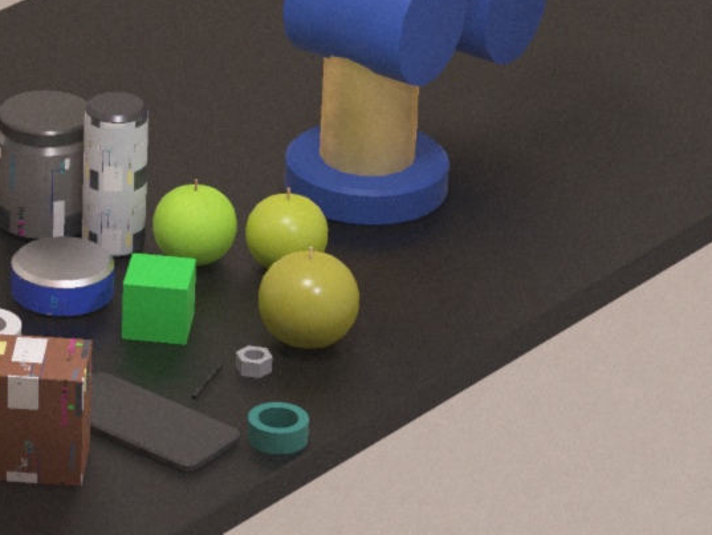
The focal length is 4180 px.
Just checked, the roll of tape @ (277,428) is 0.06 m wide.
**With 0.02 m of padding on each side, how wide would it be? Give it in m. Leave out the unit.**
0.1

